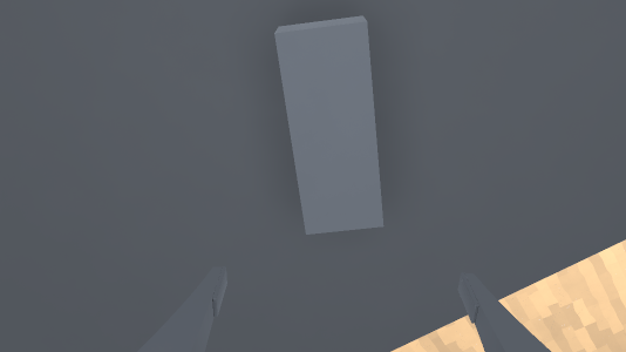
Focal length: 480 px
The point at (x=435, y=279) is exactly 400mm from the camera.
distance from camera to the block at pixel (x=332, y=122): 311mm.
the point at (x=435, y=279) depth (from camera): 400mm.
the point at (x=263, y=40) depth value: 321mm.
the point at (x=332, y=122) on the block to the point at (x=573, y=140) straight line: 182mm.
